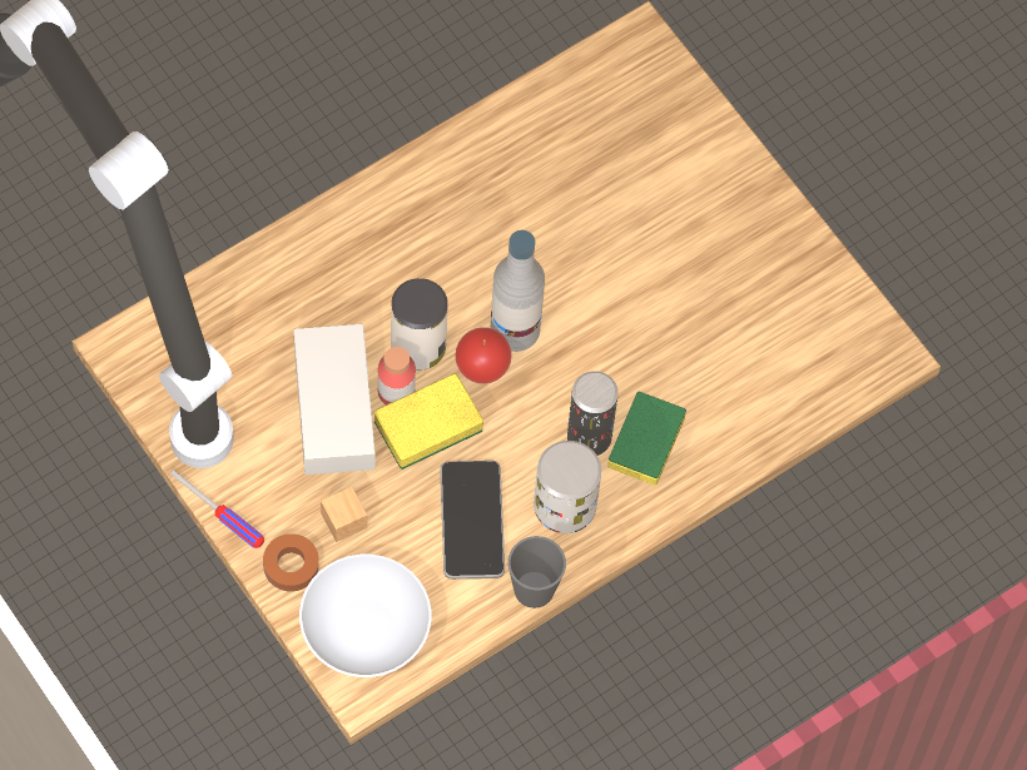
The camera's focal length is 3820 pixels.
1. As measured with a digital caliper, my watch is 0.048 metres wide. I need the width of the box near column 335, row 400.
0.08 metres
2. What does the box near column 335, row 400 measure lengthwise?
0.18 metres
